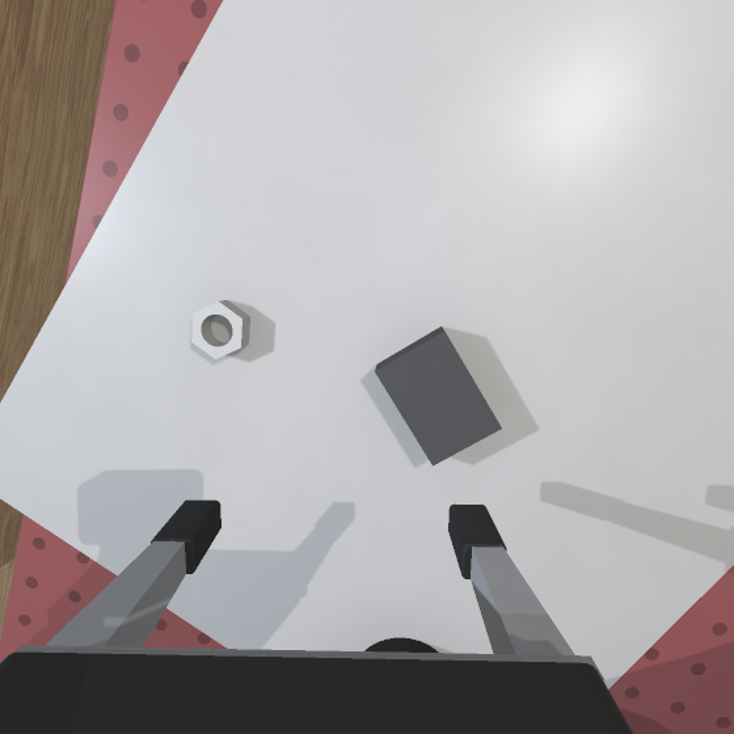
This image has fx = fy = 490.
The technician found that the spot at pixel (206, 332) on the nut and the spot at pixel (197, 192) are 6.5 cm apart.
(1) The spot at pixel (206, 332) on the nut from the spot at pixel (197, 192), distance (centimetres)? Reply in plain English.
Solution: It comes to 6.5 cm.
